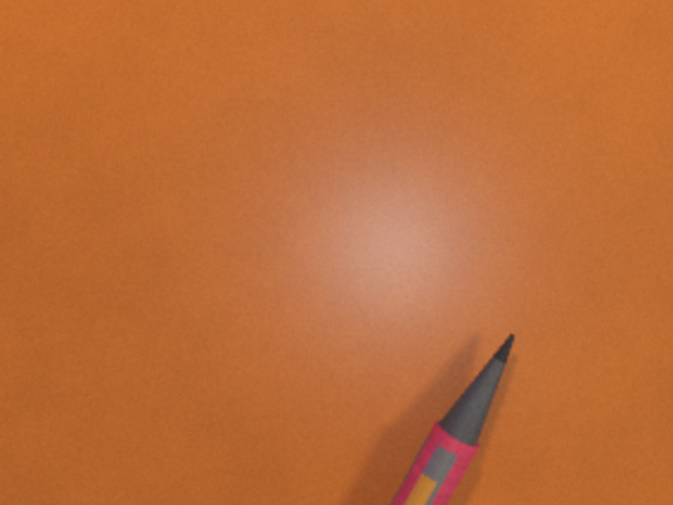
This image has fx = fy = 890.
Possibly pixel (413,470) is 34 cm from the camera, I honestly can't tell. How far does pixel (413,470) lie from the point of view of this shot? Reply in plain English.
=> The z-distance from the camera to pixel (413,470) is 26.6 cm.
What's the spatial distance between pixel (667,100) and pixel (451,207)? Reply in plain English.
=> The straight-line distance between pixel (667,100) and pixel (451,207) is 7.3 cm.
